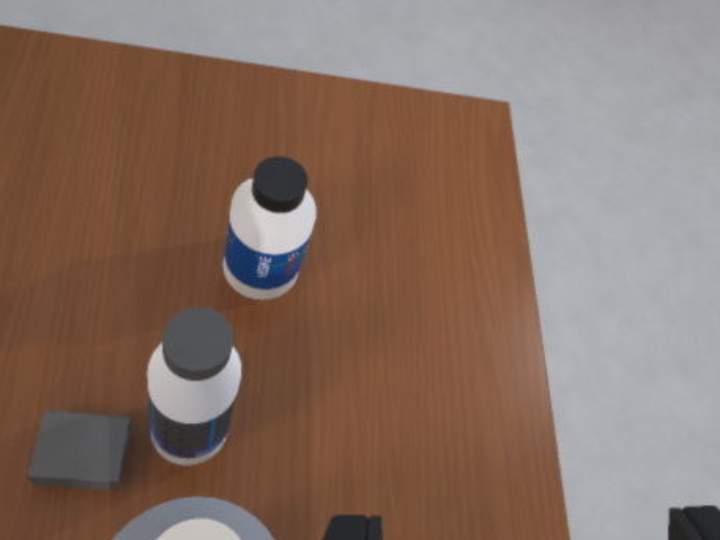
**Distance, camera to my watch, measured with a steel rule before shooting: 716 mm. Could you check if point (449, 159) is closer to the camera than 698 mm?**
yes

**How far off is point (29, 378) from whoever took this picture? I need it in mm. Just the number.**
455

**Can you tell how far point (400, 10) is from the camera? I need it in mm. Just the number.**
1795

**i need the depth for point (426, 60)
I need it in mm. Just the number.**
1736

